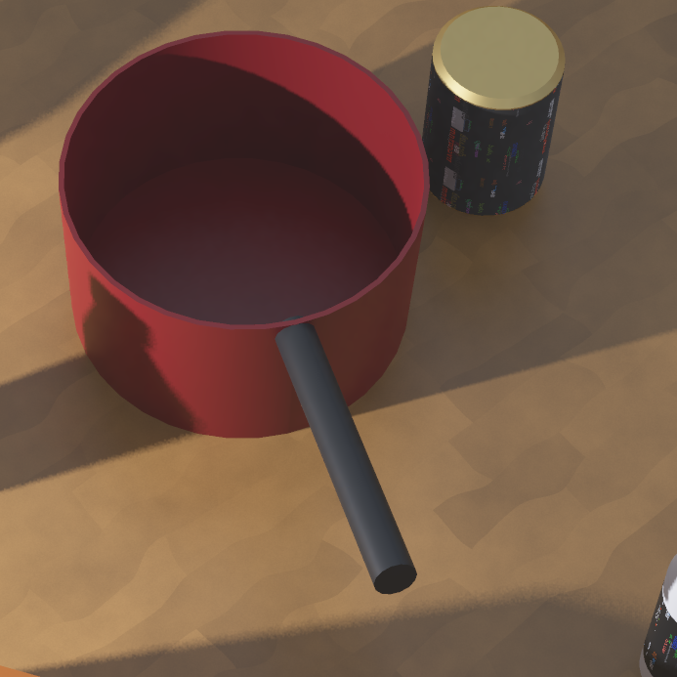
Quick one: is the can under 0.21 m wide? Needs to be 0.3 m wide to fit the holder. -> yes
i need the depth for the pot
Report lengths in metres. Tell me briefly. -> Its depth is about 1.55 m.
